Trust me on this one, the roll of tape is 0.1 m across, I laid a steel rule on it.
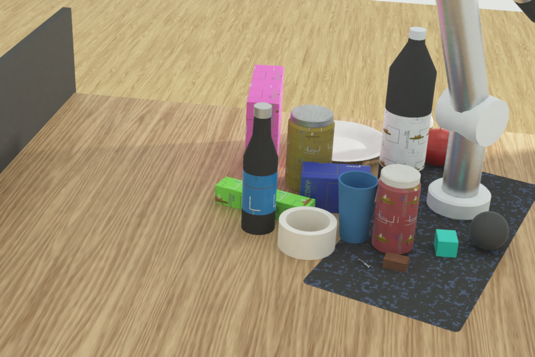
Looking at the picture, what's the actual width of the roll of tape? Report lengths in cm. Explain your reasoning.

Physical size = 10.0 cm (given)
Answer: 10.0 cm
